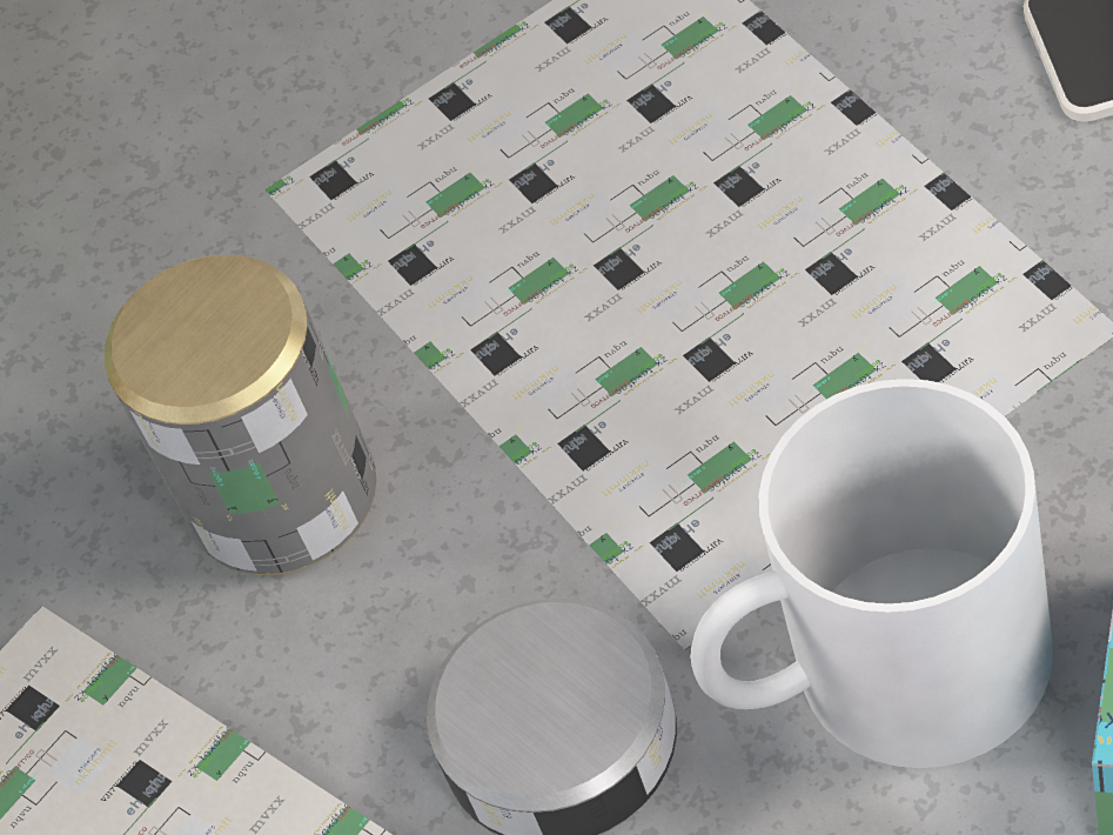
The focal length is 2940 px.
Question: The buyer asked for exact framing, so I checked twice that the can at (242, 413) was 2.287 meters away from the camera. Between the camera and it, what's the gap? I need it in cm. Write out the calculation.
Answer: Depth = 228.7 cm (your figure)
There's nothing to calculate: the depth is 228.7 cm.
